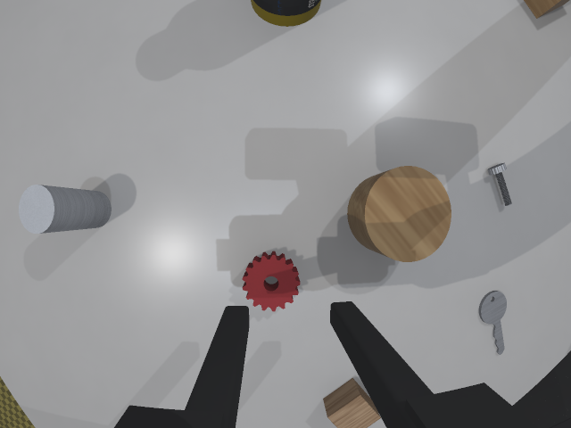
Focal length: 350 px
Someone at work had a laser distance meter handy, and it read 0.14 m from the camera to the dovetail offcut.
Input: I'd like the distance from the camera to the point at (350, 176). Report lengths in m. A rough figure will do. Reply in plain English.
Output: Its depth is about 0.22 m.
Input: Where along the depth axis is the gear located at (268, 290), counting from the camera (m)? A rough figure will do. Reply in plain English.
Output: Looks like 0.21 m.
